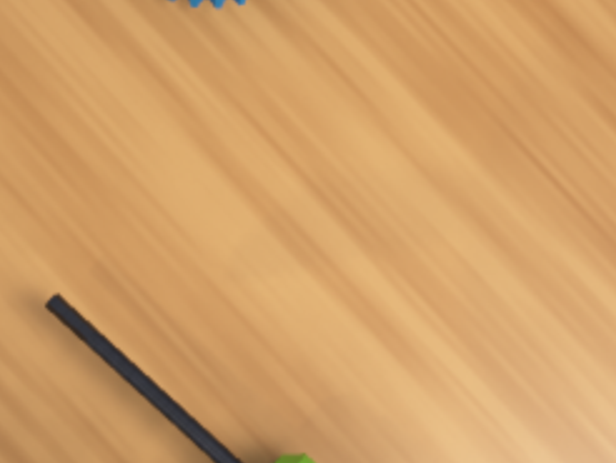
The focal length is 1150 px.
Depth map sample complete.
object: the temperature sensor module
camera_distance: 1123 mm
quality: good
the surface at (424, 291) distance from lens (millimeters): 224
